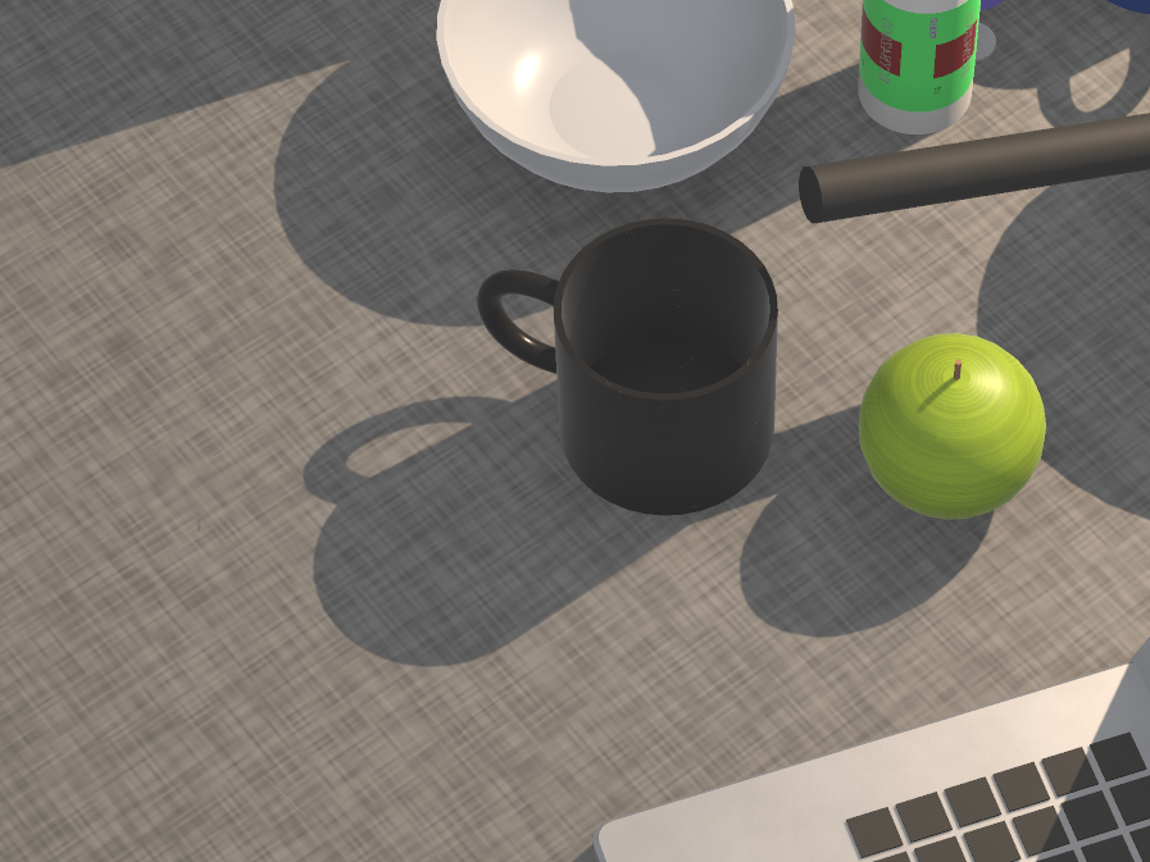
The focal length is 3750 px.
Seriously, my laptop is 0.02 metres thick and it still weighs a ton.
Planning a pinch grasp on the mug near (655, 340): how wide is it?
Somewhere near 0.09 metres.

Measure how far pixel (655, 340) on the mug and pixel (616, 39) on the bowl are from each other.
About 0.16 metres, straight-line.

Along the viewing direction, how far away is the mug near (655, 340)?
1.49 metres, roughly.

